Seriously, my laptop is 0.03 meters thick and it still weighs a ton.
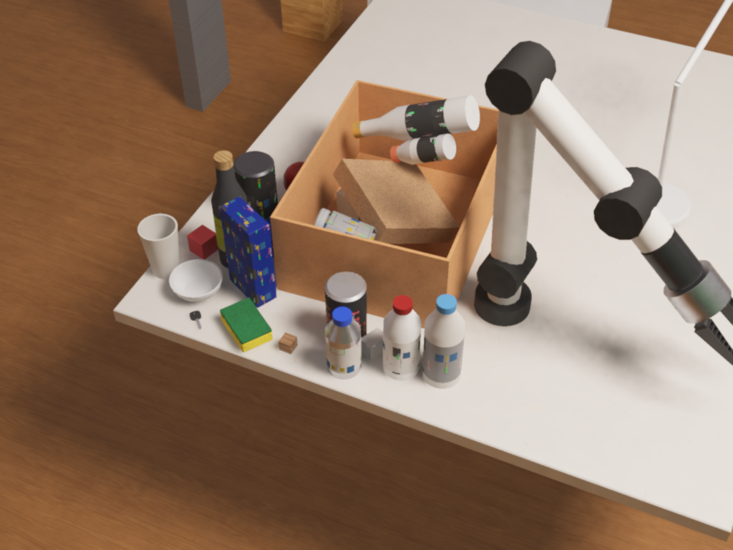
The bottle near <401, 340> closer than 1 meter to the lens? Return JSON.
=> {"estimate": false}
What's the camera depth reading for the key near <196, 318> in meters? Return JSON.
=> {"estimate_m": 1.74}
